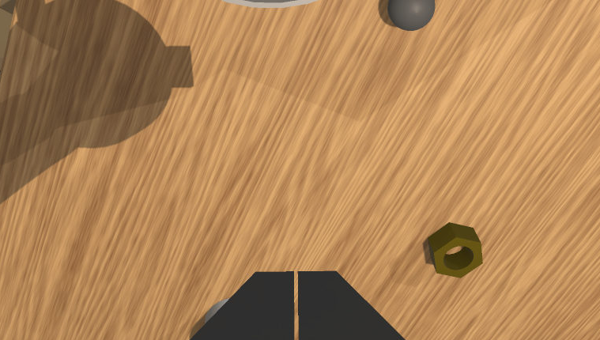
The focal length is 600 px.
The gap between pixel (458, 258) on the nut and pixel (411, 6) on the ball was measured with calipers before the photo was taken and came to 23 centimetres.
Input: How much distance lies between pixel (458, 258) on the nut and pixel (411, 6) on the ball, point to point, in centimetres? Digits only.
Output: 23
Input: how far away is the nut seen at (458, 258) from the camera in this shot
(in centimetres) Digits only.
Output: 50.4
